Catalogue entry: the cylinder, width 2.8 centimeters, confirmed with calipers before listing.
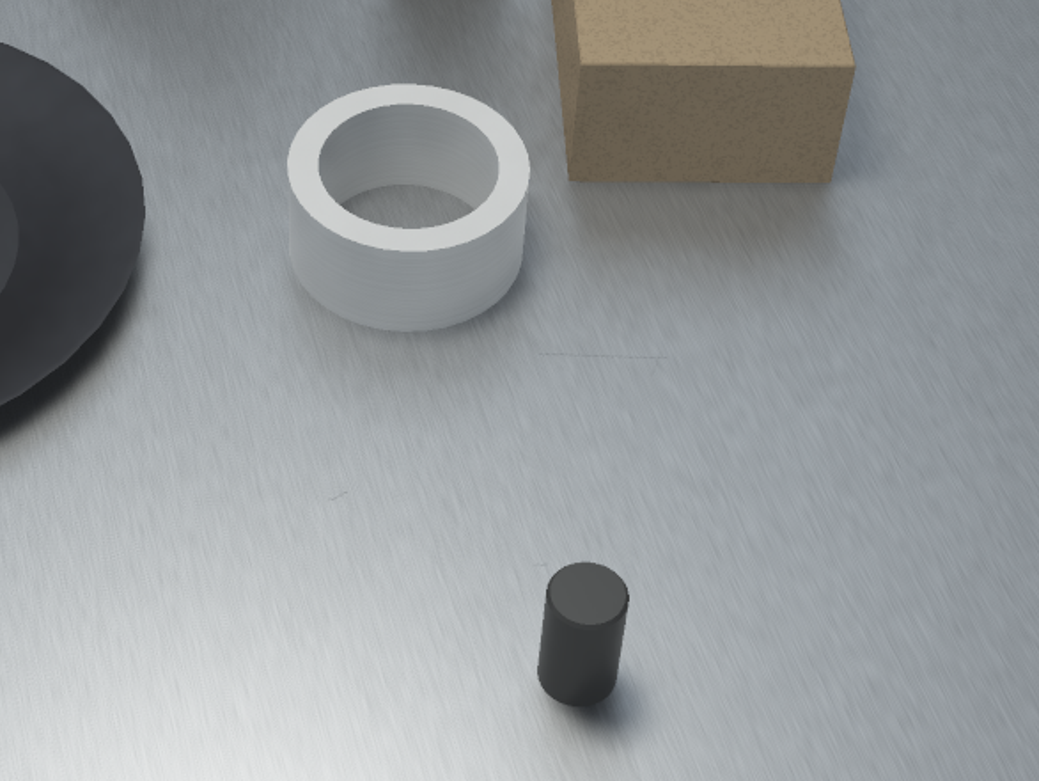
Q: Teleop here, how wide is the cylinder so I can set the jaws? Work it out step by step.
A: True span = 2.8 cm, as given
There's nothing to calculate: the width is 2.8 cm.
